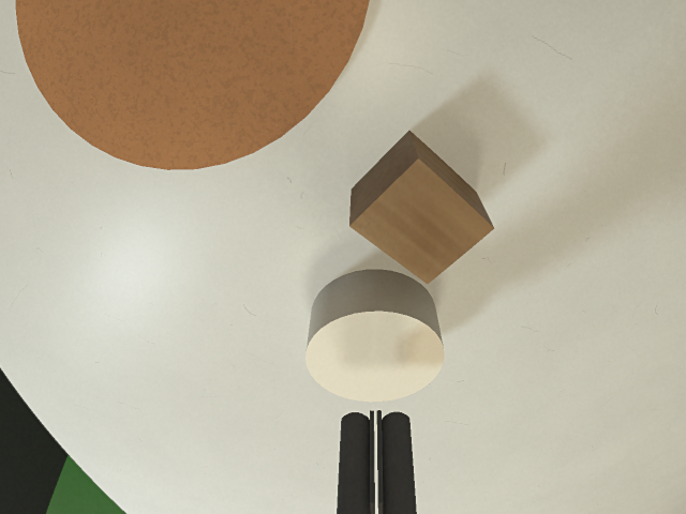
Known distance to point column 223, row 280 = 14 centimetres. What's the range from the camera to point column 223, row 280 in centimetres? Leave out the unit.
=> 14
